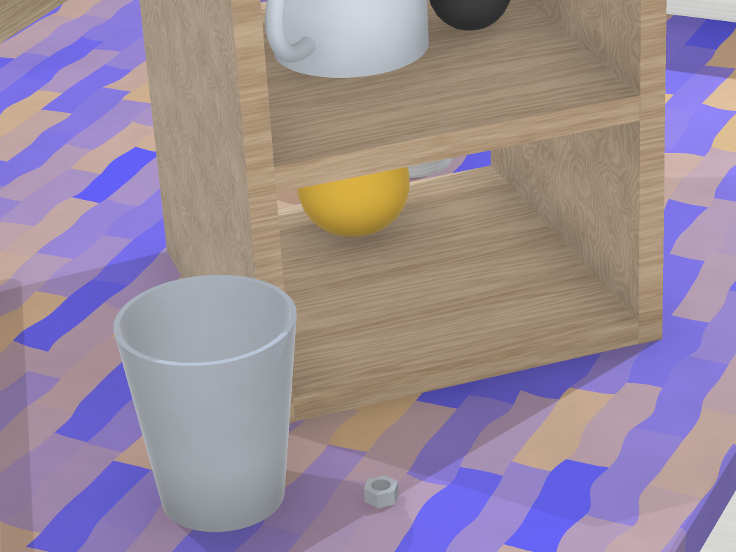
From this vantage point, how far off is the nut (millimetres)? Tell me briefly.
The depth is 1123mm.

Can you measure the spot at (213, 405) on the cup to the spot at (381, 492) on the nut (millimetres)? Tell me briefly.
It's about 111mm.

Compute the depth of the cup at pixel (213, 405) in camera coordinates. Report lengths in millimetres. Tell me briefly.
Roughly 1068mm from the viewpoint.

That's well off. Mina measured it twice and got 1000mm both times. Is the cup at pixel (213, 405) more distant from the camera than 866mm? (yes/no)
yes

